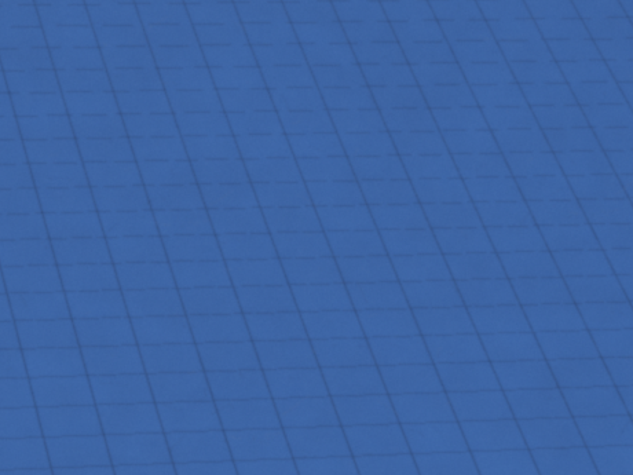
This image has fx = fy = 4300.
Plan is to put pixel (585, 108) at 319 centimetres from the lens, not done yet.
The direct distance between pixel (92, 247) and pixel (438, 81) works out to 33 centimetres.
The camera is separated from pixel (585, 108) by 277 centimetres.
